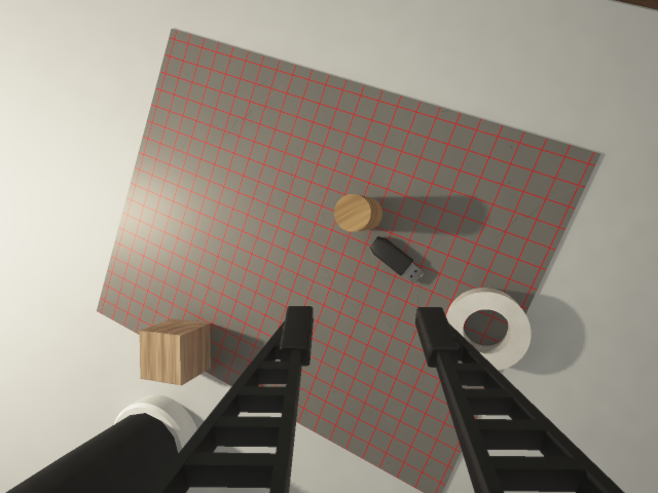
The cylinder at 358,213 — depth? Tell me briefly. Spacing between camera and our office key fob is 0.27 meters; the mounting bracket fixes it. Maybe 0.279 meters.
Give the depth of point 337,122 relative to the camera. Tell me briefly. Maybe 0.326 meters.
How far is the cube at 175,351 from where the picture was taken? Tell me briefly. Depth: 0.337 meters.
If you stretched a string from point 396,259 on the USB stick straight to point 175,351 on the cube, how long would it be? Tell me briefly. About 0.199 meters apart.
